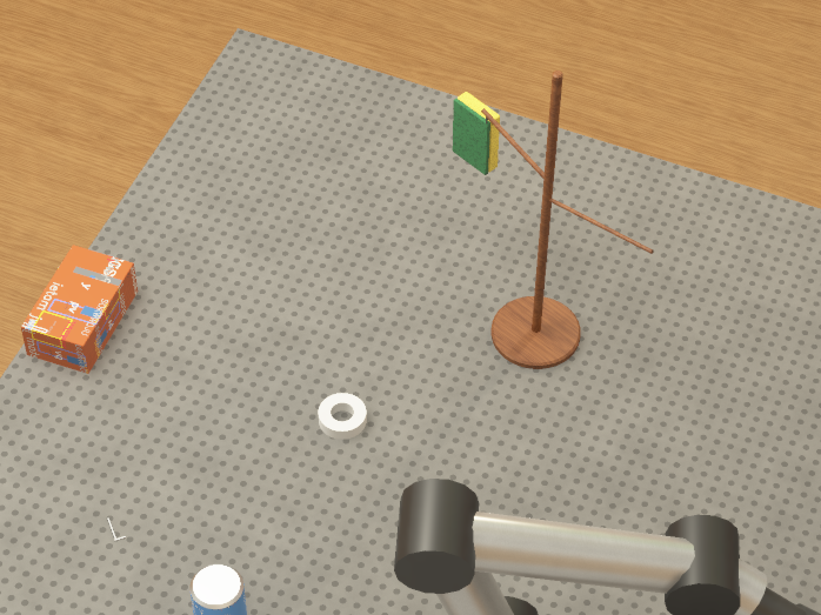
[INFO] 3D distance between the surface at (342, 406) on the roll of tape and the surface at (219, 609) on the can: 1.4 ft
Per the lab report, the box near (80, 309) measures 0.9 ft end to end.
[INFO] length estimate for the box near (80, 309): 0.9 ft
